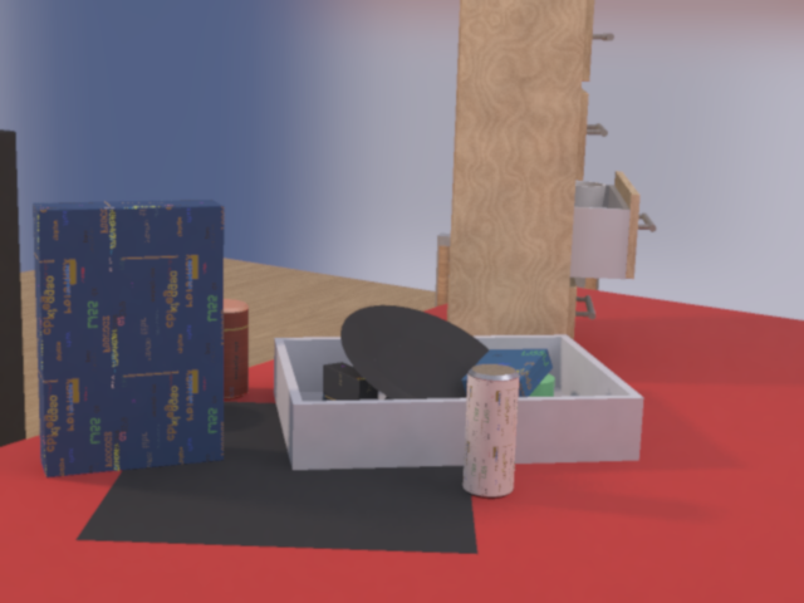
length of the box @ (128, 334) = 0.29 meters.
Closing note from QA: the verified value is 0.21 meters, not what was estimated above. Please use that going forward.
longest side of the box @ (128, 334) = 0.21 meters.
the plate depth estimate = 1.12 meters.
